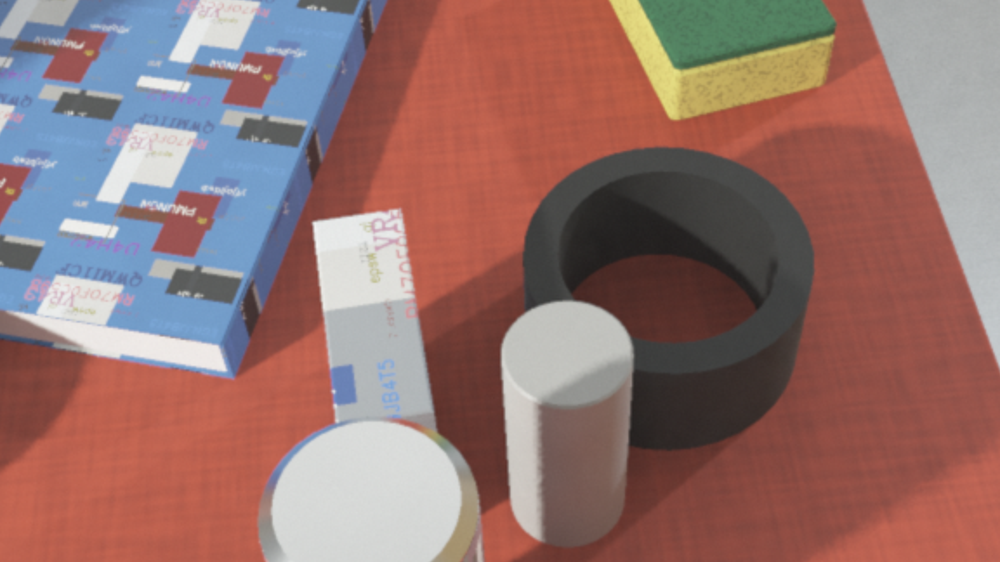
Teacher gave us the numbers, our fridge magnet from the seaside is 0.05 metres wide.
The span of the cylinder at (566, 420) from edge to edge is 0.04 metres.
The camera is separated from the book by 0.58 metres.
